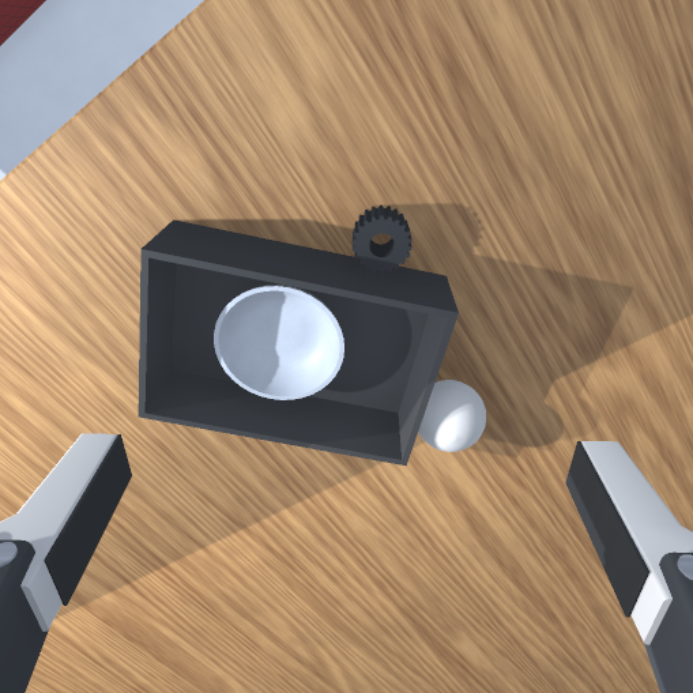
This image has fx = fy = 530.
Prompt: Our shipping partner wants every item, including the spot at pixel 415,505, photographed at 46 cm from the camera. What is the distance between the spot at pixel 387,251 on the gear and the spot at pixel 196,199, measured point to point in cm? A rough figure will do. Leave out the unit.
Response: 12

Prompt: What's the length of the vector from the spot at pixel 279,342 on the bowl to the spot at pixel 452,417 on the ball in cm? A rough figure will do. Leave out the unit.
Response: 13

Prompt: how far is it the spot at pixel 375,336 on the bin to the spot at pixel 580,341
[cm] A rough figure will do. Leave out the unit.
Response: 14

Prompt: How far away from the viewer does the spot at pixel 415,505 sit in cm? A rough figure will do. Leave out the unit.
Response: 45

